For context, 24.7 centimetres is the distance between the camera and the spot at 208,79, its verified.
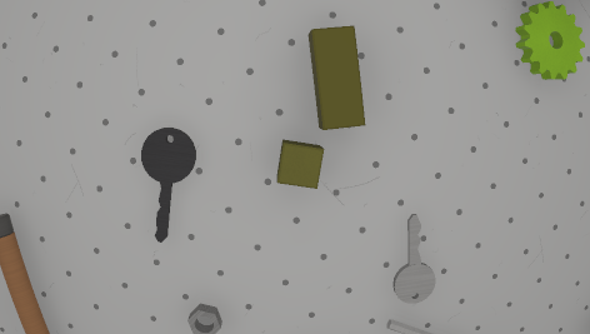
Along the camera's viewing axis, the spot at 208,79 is 24.7 centimetres out.
